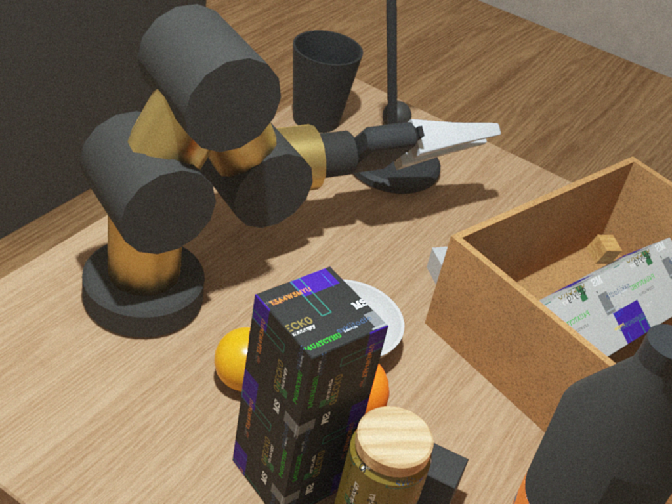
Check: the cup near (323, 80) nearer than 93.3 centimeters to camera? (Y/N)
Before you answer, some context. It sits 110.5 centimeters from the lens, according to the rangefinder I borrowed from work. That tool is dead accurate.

N.

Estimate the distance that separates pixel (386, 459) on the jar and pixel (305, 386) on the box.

7.9 centimeters.

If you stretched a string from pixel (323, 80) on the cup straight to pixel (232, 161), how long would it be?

29.7 centimeters.

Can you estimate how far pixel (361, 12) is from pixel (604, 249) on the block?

239.1 centimeters.

